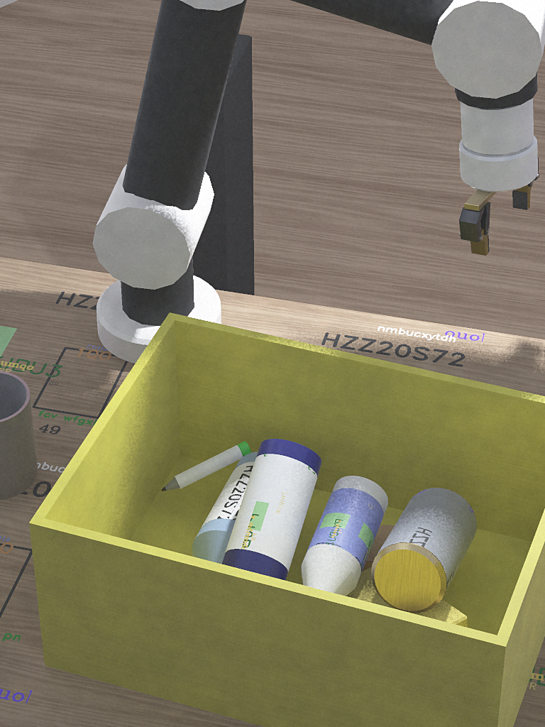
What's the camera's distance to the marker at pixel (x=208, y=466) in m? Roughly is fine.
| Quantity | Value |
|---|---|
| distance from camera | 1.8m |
Relative to the camera, the marker at pixel (x=208, y=466) sits at a depth of 1.8m.
